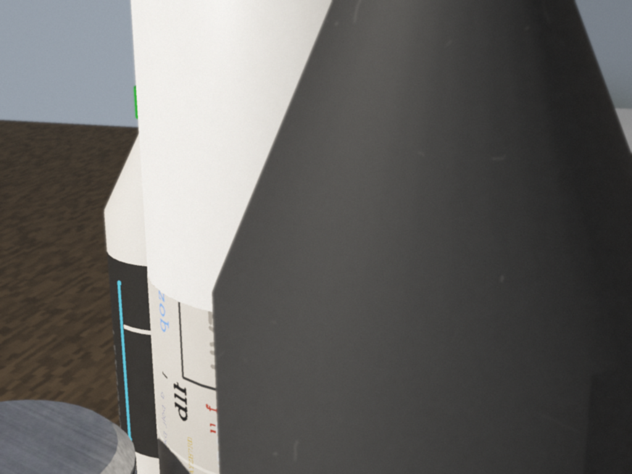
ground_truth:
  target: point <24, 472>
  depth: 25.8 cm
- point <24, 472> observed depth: 25.8 cm
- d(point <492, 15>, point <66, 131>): 595.4 cm
